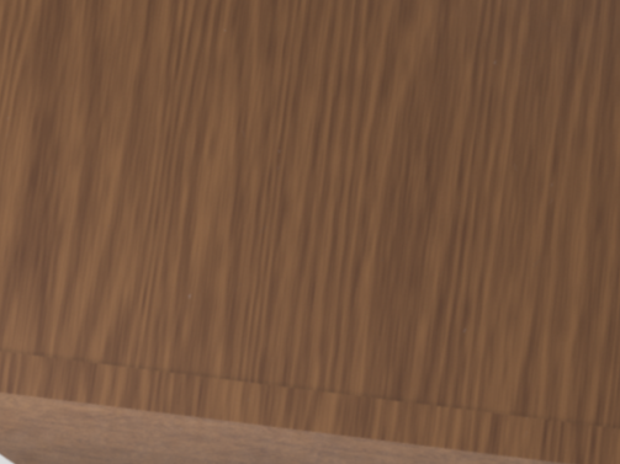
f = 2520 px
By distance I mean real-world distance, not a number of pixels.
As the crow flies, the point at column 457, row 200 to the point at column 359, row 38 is 6 centimetres.
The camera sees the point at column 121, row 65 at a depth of 78 centimetres.
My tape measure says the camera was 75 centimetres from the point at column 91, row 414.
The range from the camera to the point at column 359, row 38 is 73 centimetres.
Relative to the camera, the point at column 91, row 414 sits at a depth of 75 centimetres.
